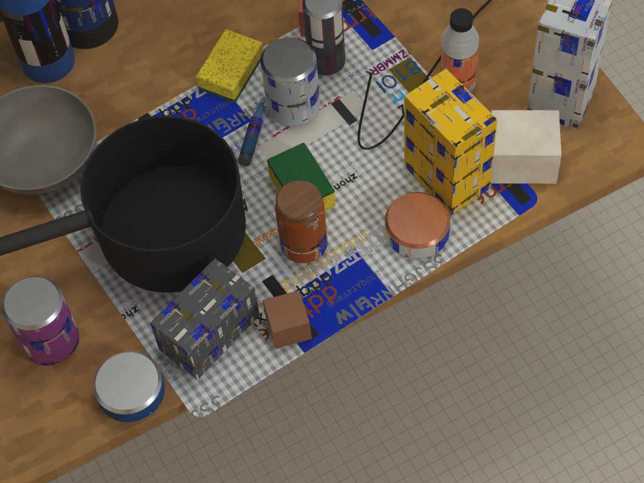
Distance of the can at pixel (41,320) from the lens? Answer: 172cm
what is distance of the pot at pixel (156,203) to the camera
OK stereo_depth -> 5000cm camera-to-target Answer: I think there's been a mix-up: it looks like 191cm, not 5000cm.
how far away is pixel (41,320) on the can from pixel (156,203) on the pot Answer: 27cm
